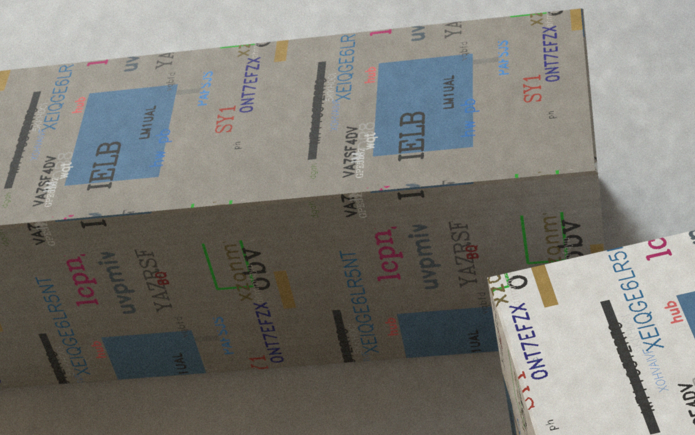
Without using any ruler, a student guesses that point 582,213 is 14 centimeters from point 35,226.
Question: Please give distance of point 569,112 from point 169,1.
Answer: 25.9 centimeters.

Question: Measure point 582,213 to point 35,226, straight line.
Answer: 16.1 centimeters.

